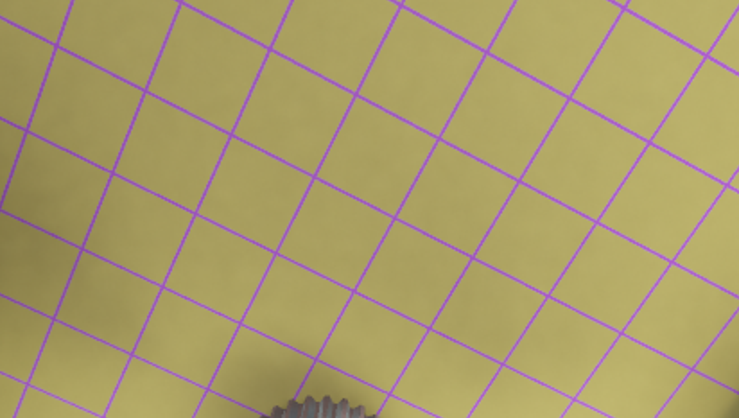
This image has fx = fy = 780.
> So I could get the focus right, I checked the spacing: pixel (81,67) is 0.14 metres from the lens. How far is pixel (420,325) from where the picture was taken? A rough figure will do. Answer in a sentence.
The distance between the lens and pixel (420,325) is 0.15 metres.
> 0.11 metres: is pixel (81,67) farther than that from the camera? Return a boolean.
true
